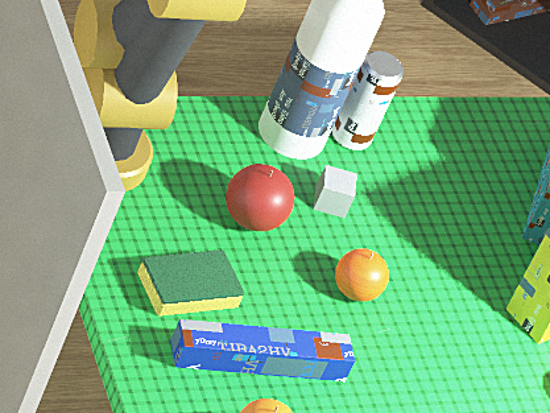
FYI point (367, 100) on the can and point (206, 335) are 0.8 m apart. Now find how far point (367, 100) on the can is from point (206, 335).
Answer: You said it's 0.8 m.
